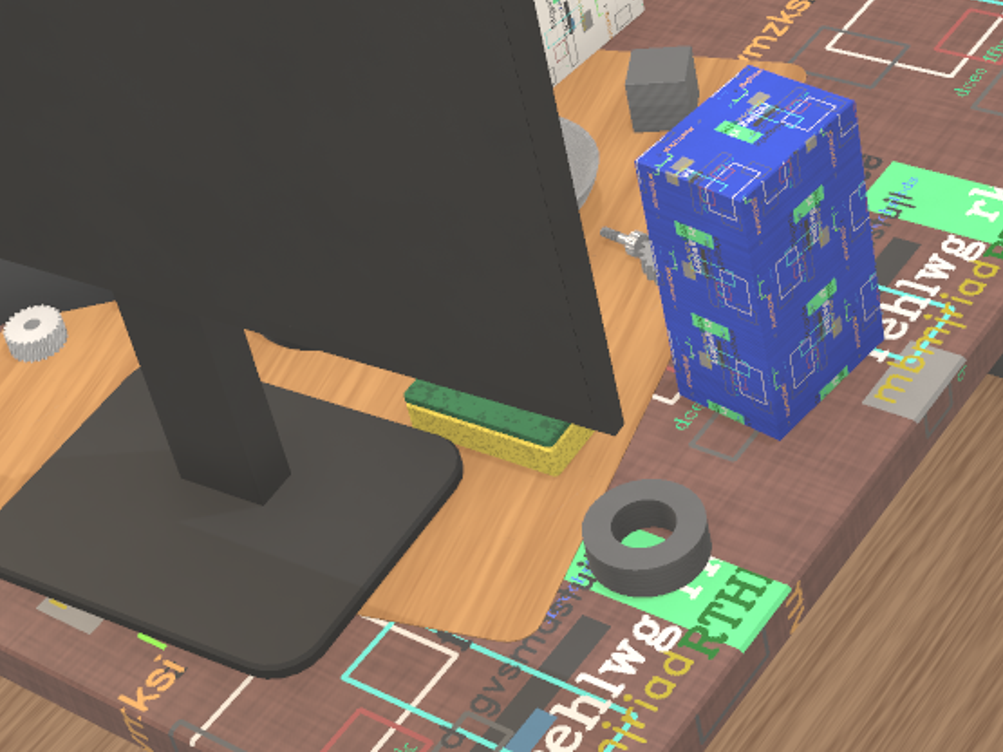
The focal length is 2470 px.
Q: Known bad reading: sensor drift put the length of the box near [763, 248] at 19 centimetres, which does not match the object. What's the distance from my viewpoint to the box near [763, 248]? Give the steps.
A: True span ≈ 18.3 cm
Endpoints: (737, 72), (783, 436)
Span in the image = √((783 − 737)² + (436 − 72)²) = 367 px
Depth = focal length × true span / span in the image = 2470 × 18.3 / 367 = 123.2 cm
